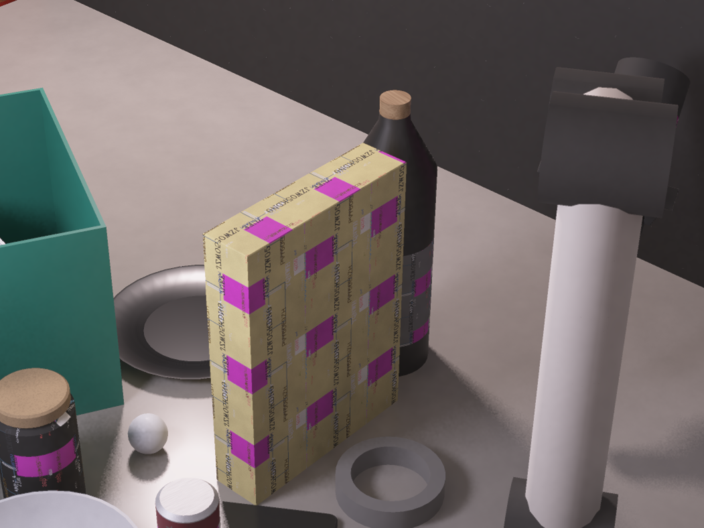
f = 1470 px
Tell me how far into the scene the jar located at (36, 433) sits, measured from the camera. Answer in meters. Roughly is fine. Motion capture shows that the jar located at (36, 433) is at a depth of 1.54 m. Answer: Along the camera's viewing axis, the jar located at (36, 433) is 1.54 m out.
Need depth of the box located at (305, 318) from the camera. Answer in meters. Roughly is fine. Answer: The box located at (305, 318) is at a depth of 1.57 m.
